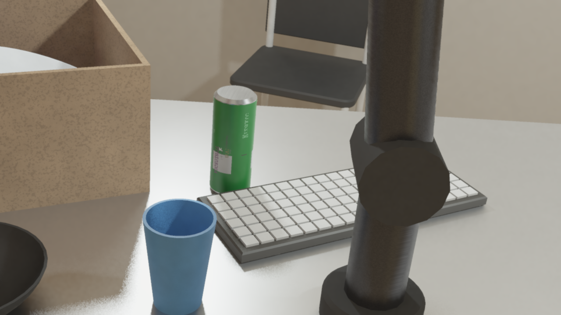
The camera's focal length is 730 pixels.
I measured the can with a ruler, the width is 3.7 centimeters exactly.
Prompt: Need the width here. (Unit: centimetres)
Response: 3.7

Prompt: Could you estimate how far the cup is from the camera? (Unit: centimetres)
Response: 48.5

